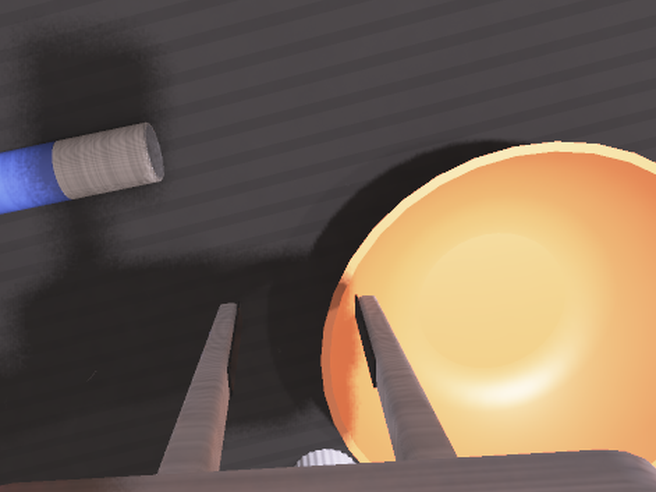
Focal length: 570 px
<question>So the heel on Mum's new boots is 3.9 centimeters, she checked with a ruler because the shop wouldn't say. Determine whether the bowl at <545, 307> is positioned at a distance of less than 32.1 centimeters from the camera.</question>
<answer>Yes</answer>
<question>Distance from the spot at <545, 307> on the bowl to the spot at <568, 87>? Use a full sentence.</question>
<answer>The spot at <545, 307> on the bowl and the spot at <568, 87> are 8.7 centimeters apart.</answer>
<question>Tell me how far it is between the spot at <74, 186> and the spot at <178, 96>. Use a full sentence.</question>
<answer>Between the spot at <74, 186> and the spot at <178, 96>, the distance is 4.8 centimeters.</answer>
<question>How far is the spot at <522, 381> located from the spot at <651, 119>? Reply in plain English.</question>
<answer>Straight-line distance, the spot at <522, 381> to the spot at <651, 119>: 11.5 centimeters.</answer>
